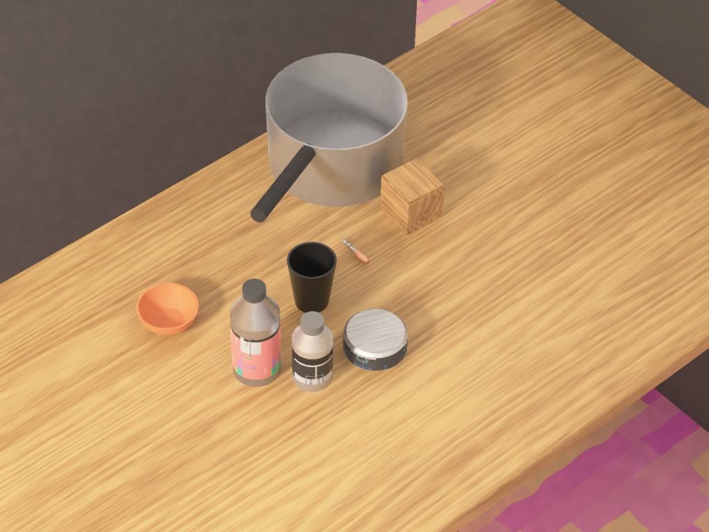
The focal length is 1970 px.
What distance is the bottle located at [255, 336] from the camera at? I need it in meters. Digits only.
2.48
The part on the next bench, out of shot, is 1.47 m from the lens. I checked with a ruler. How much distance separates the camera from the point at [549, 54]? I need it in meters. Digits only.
3.01
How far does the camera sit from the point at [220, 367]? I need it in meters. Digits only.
2.58
